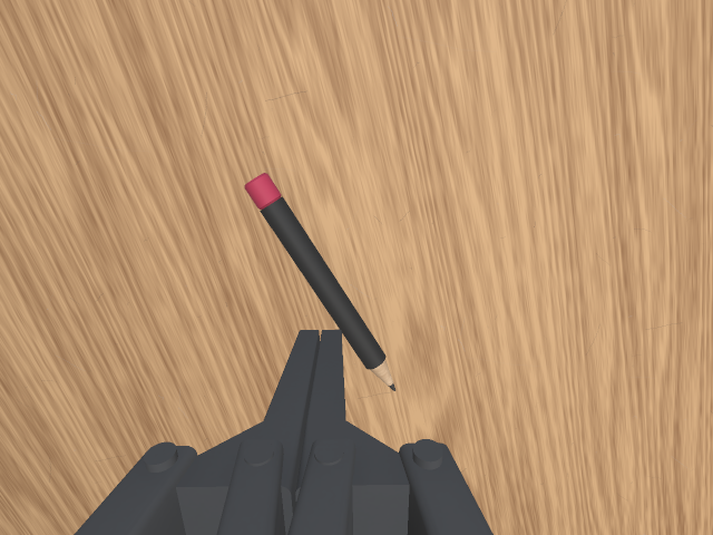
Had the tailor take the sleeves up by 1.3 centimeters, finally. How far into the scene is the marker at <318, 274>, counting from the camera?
Roughly 18.4 centimeters.

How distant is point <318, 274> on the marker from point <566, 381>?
Roughly 15.2 centimeters.

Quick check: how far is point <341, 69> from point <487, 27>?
Roughly 6.4 centimeters.

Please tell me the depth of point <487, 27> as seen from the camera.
Roughly 16.5 centimeters.

